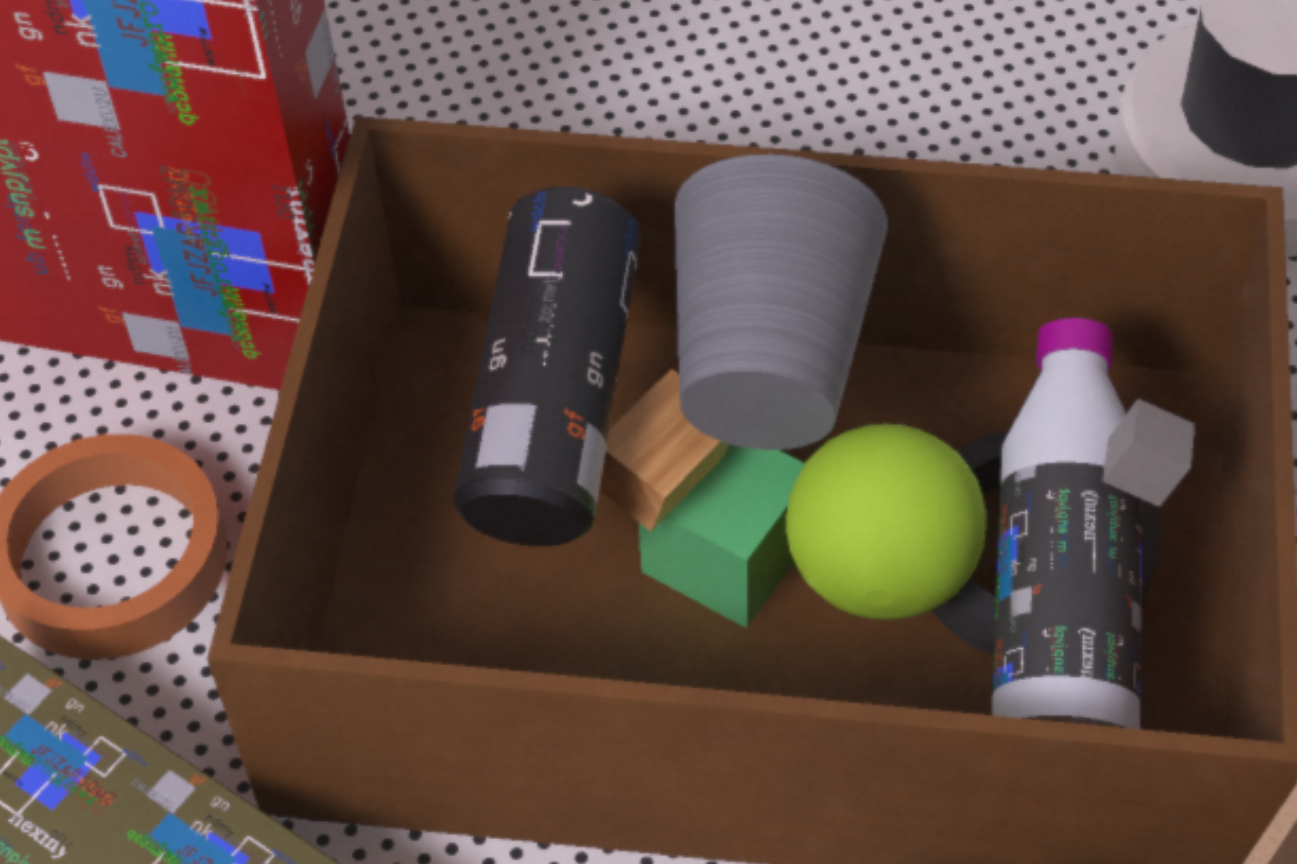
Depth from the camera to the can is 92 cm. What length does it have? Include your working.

Depth = 92.0 cm, as given
Opposite edges: (516, 541), (587, 190)
Size in the image = sqrt((587 - 516)^2 + (541 - 190)^2) = 358 px
Focal length: about 2430 px
Real size = depth * size in the image / focal length = 92.0 * 358 / 2430 = 13.6 cm
